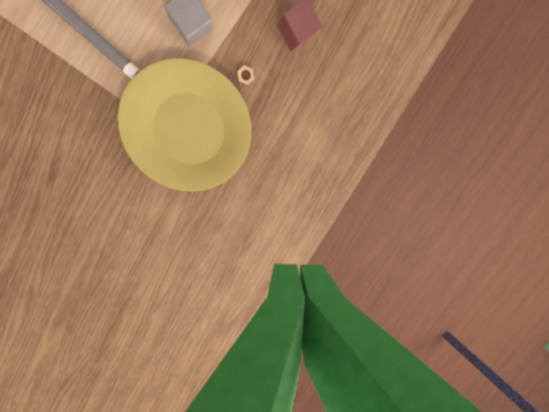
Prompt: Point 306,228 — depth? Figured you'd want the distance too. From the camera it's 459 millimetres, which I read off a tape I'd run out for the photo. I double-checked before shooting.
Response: From what you told me, 459 millimetres.

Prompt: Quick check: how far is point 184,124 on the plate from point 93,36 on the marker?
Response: It comes to 135 millimetres.

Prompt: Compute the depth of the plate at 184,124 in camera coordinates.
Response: 354 millimetres.

